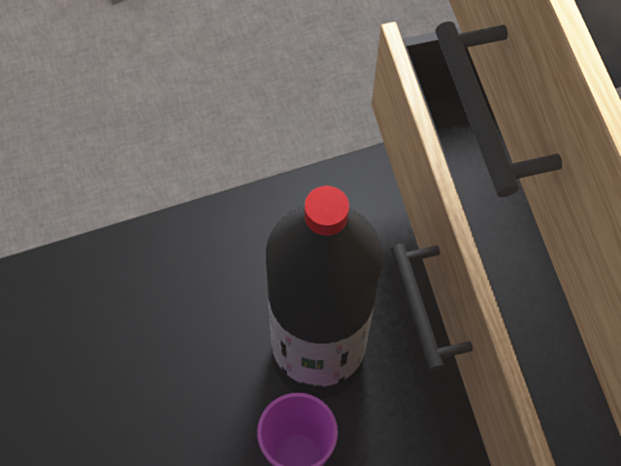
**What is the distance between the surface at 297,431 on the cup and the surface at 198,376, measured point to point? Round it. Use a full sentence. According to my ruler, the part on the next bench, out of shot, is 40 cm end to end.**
The 3D distance between the surface at 297,431 on the cup and the surface at 198,376 comes to 11 cm.

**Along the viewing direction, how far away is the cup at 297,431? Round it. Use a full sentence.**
The depth of the cup at 297,431 is 90 cm.

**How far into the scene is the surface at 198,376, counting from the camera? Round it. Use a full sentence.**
The depth at the surface at 198,376 is 94 cm.

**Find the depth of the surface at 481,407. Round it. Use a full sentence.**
The surface at 481,407 has a depth from the camera of 74 cm.

